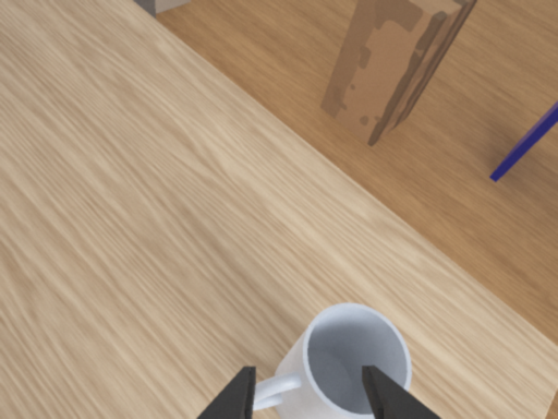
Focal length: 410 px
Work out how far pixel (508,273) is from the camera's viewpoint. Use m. 1.486
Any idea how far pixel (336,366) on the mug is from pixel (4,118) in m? 0.437
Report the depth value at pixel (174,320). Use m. 0.369
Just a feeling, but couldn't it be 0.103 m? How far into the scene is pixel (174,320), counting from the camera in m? 0.369
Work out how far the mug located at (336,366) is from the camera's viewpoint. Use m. 0.37
